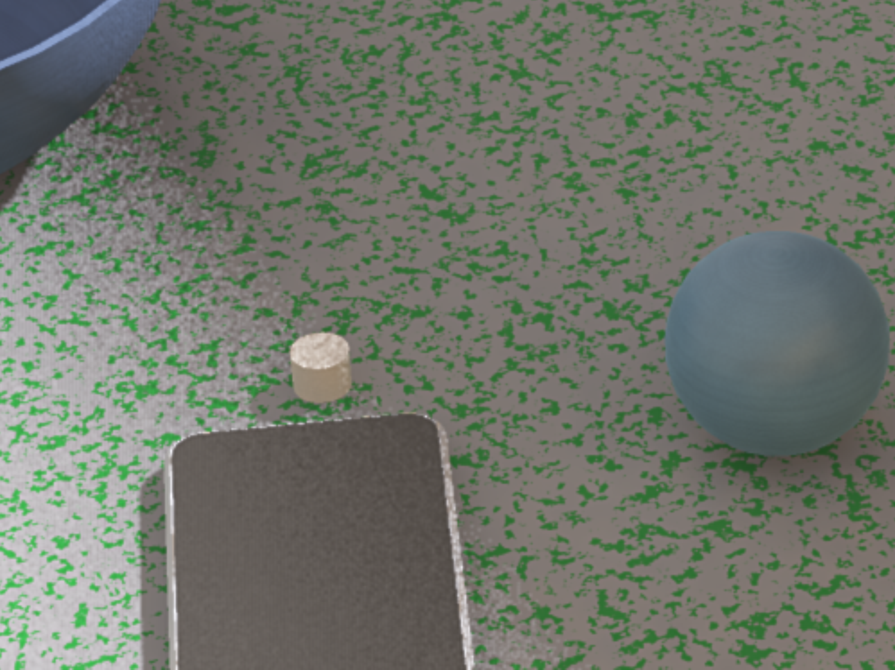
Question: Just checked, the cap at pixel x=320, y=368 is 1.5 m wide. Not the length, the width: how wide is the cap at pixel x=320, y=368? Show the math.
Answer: 1.5 m can't be right, so I'll go by the picture.
Depth ≈ 104.0 cm
Edge pixels: (291, 368), (348, 368)
Apparent span = 348 − 291 = 57 px
Focal length ≈ 4030 px
Physical span = depth × apparent span ÷ focal length = 104.0 × 57 ÷ 4030 = 1.5 cm
